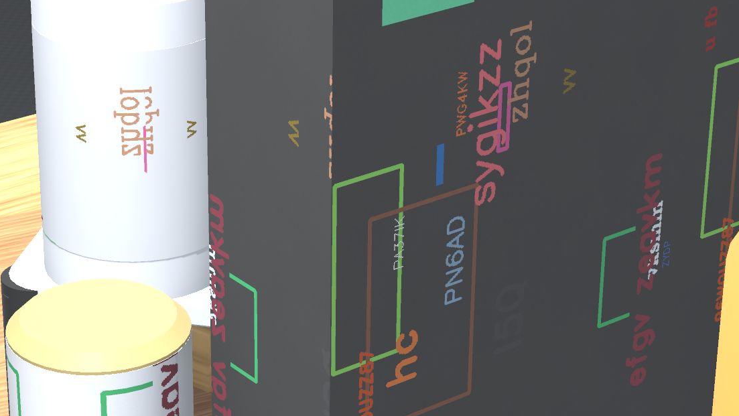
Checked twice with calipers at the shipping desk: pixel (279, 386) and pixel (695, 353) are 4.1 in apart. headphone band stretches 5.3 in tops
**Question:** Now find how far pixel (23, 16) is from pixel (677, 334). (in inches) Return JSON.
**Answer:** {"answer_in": 76.5}

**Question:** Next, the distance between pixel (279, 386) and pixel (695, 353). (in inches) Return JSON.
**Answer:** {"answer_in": 4.1}

